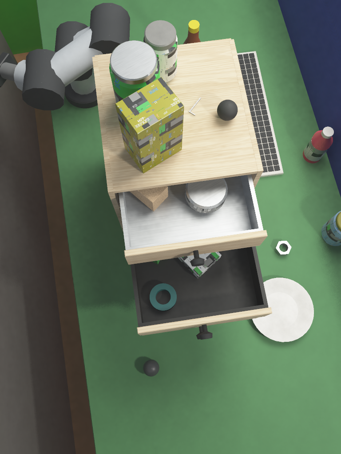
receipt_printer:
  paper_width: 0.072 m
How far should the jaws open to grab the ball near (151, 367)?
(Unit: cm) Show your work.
Distance ~ 113.5 cm
Endpoints: (143, 367), (159, 367)
Apparent size = 159 - 143 = 16 px
Focal length ~ 440 px
Physical size = distance * apparent size / focal length = 113.5 * 16 / 440 = 4.1 cm
